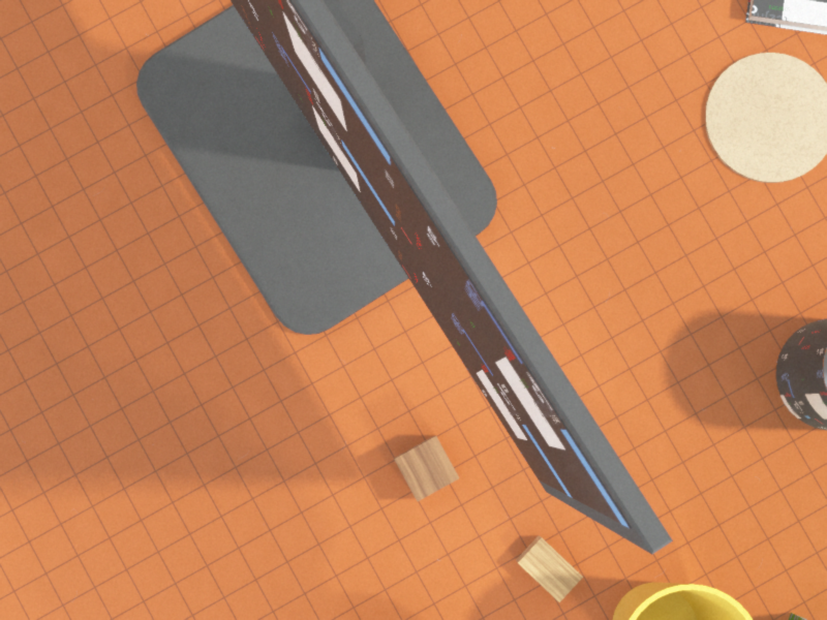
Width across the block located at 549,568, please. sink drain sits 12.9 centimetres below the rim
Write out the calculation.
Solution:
Depth ≈ 86.0 cm
Opposite edges: (537, 581), (560, 556)
Span in the image = √((560 - 537)² + (581 - 556)²) = 34 px
Focal length ≈ 1330 px
Real span = depth · span in the image / focal length = 86.0 · 34 / 1330 = 2.2 cm
